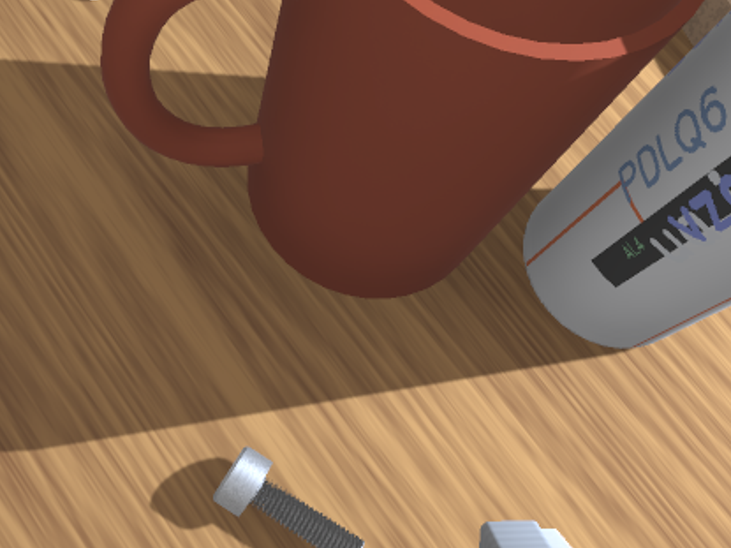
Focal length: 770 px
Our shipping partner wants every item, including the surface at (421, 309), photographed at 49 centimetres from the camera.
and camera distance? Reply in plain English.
The camera is separated from the surface at (421, 309) by 21.9 centimetres.
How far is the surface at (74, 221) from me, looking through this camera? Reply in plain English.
Measured from the camera, the surface at (74, 221) is 20.4 centimetres away.
